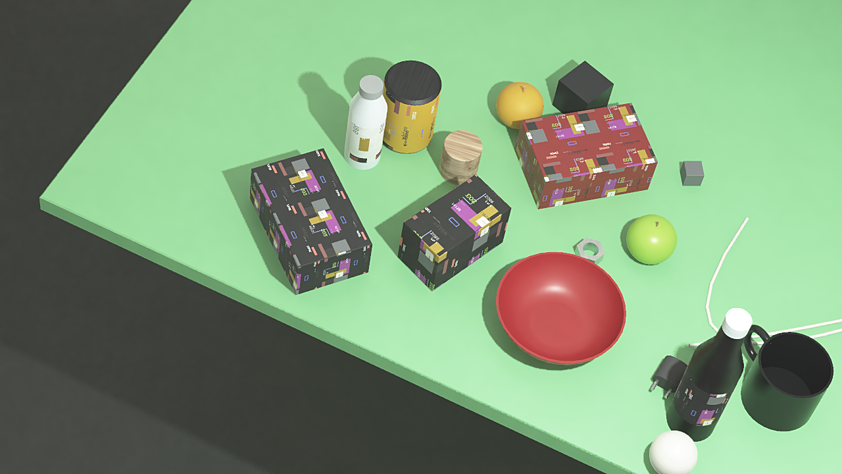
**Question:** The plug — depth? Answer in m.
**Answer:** Approximately 2.16 meters.

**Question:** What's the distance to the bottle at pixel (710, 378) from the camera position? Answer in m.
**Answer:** Approximately 2.02 meters.

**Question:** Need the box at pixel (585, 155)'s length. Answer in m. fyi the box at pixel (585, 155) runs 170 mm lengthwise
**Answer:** 0.17 meters.

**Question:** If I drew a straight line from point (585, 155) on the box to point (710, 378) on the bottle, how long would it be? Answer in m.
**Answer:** Approximately 0.39 meters.

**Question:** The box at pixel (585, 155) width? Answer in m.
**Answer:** Approximately 0.12 meters.

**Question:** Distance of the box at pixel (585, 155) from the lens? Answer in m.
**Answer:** Approximately 2.29 meters.

